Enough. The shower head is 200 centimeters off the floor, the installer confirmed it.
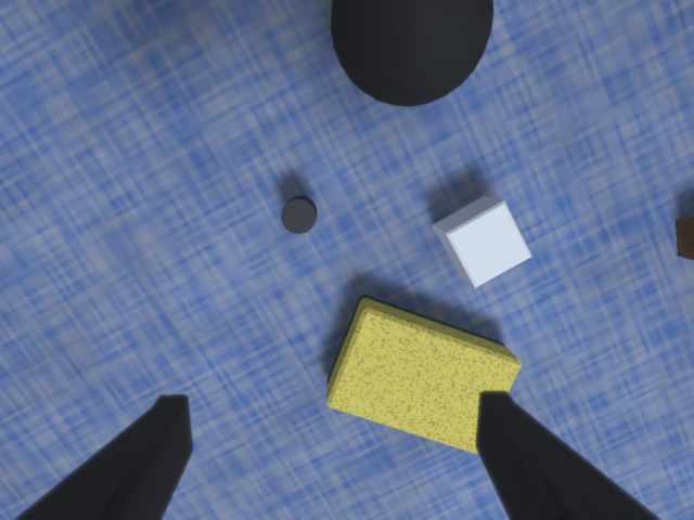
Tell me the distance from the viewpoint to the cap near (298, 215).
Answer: 22.3 centimeters
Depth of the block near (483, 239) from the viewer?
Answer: 21.9 centimeters
